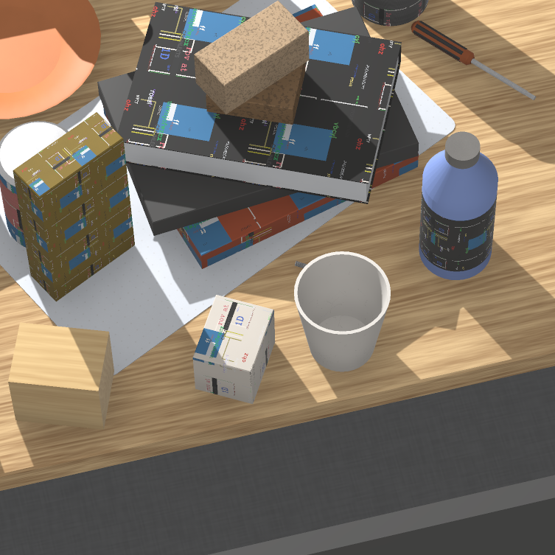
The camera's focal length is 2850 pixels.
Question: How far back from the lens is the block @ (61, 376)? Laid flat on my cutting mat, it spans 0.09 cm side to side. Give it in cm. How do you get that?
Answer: 0.09 cm can't be right, so I'll go by the picture.
Physical size ~ 9.2 cm
Edges: (10, 370), (112, 381)
Size in pixels = sqrt((112 - 10)**2 + (381 - 370)**2) = 103 px
Depth = focal length * physical size / size in pixels = 2850 * 9.2 / 103 = 254.6 cm
